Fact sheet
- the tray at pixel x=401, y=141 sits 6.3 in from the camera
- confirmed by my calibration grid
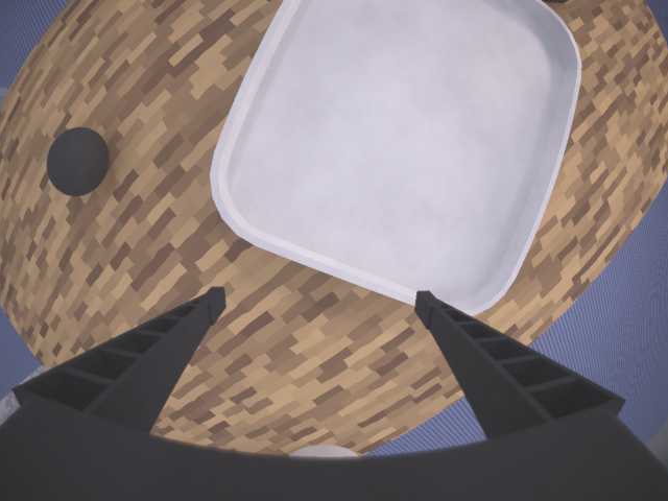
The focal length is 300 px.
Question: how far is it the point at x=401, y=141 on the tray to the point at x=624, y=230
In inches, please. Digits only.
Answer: 9.2

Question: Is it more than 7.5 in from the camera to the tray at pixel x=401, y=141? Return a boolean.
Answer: False

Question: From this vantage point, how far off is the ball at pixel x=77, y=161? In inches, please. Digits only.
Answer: 4.7

